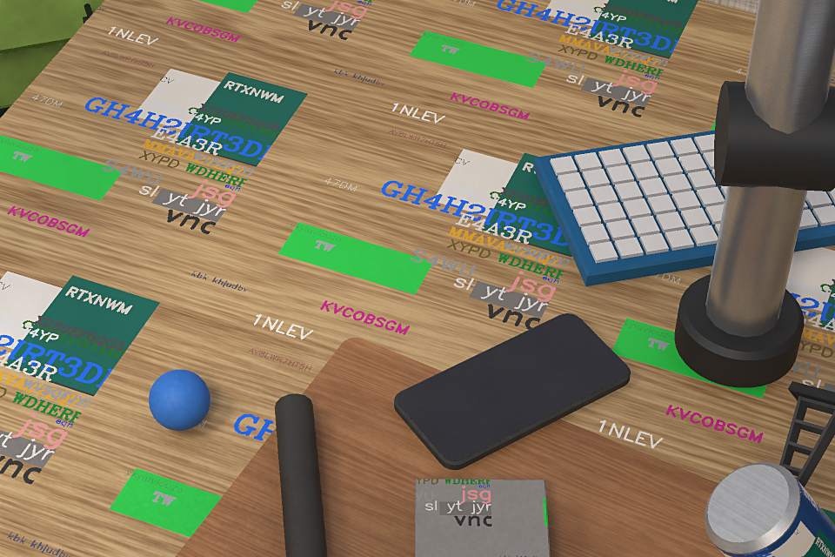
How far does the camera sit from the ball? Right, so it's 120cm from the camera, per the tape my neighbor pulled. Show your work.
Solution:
Distance: about 120.0 cm, as given
There's nothing to calculate: the depth is 120.0 cm.
